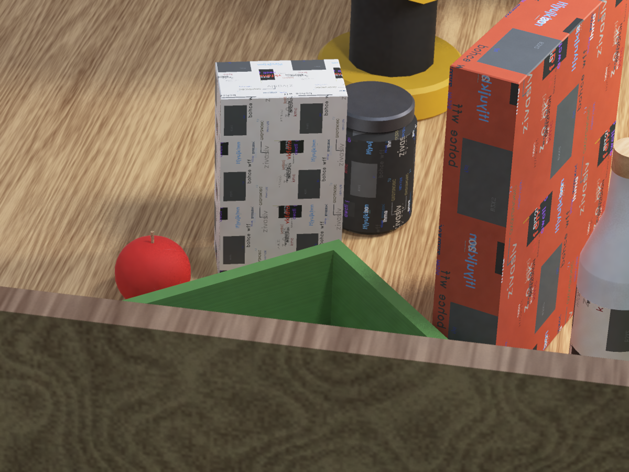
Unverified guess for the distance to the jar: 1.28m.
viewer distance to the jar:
1.78m.
